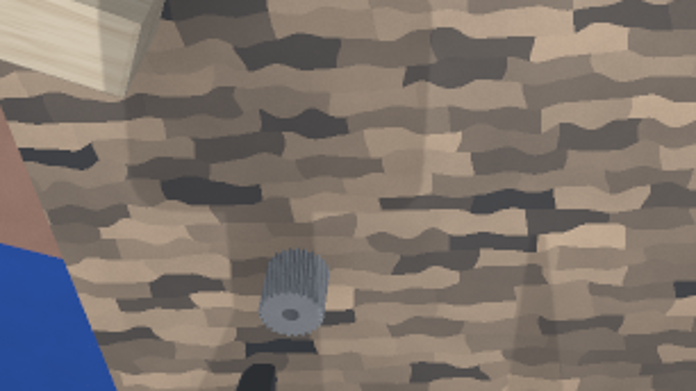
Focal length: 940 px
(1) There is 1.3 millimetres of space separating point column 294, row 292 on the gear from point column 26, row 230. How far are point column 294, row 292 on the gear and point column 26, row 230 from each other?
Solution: I think there's been a mix-up: it looks like 94 millimetres, not 1.3 millimetres.
